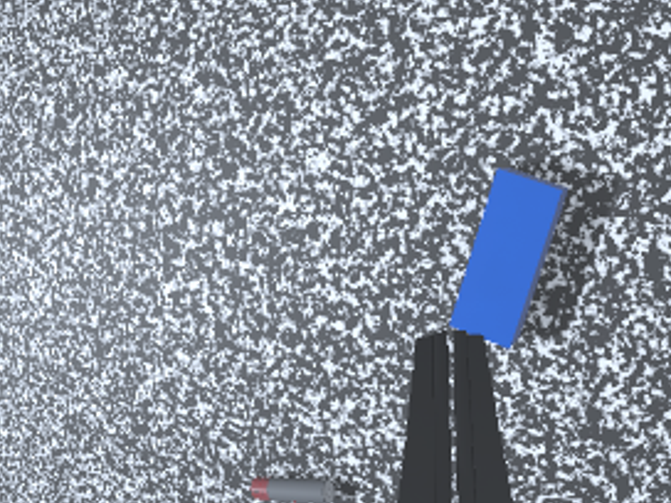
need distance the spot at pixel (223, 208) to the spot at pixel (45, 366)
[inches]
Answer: Estimated: 8 inches.
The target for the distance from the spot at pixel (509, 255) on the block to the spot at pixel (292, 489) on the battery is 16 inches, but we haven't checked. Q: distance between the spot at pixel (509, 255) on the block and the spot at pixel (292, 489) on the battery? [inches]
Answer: Somewhere around 7 inches.
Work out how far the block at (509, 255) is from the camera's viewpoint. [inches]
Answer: Roughly 12 inches.
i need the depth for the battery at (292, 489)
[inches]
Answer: The camera is 15 inches from the battery at (292, 489).
